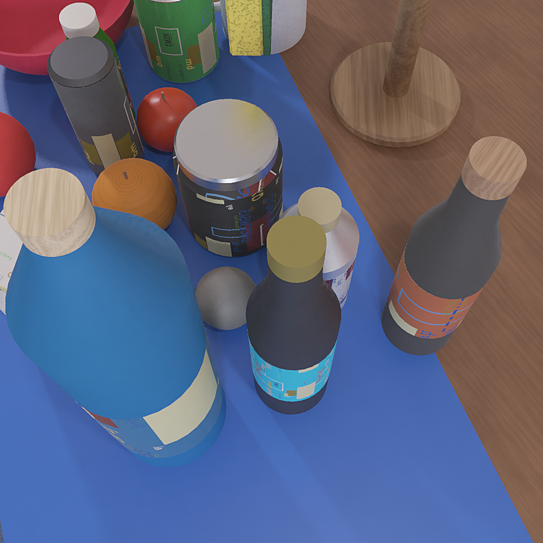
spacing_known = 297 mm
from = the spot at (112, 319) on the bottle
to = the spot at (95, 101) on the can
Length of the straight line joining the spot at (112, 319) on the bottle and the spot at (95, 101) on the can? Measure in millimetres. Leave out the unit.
297
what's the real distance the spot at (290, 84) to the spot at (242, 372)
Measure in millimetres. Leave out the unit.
309
